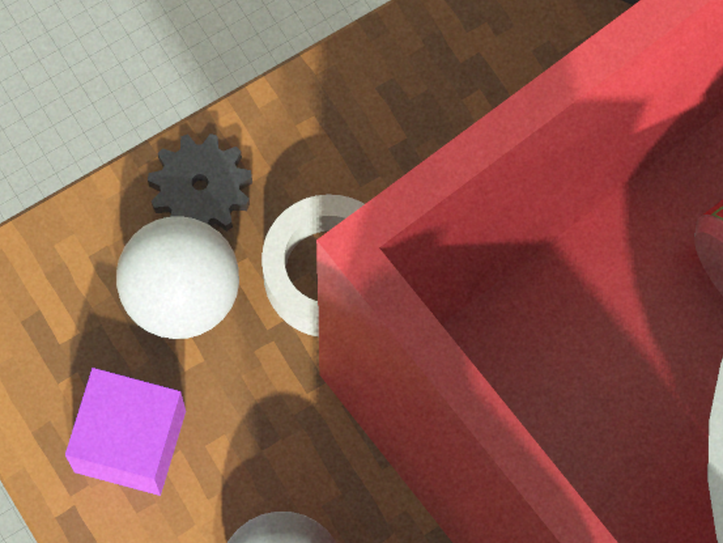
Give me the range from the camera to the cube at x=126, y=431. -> 821 millimeters
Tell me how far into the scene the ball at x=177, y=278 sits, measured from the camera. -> 824 millimeters
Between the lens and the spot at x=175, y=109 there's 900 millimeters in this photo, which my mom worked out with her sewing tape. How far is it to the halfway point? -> 450 millimeters
